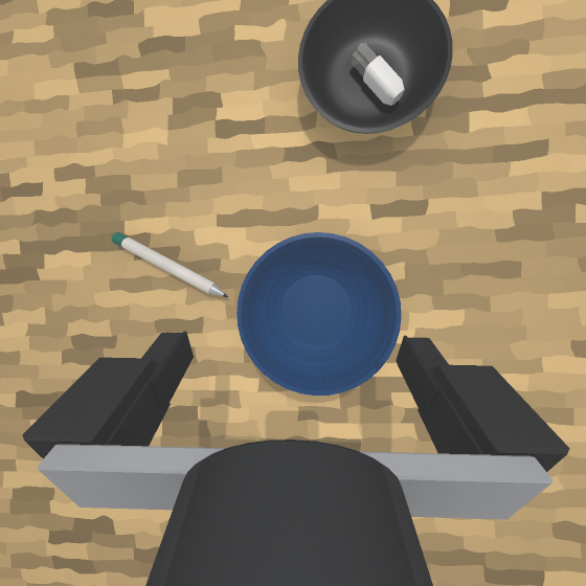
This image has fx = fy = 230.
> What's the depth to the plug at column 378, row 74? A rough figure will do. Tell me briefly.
About 16 centimeters from the camera.
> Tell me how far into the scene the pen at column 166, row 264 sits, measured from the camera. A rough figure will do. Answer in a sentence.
The depth is 19 centimeters.
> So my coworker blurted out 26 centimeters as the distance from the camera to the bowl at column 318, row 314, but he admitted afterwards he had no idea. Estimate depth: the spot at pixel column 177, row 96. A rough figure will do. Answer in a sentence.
The spot at pixel column 177, row 96 sits about 19 centimeters away.
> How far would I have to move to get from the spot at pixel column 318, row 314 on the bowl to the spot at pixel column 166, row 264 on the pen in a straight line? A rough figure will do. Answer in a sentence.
It comes to 13 centimeters.
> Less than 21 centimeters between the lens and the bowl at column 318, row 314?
yes
